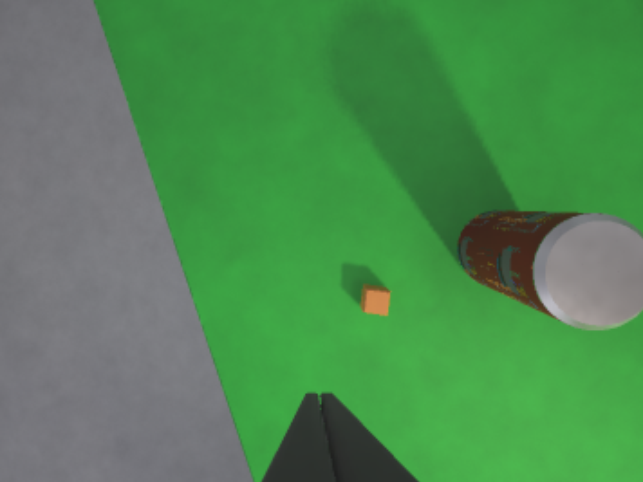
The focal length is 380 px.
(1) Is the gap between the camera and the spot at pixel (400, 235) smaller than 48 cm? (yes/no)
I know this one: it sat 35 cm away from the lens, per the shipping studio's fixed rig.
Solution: yes
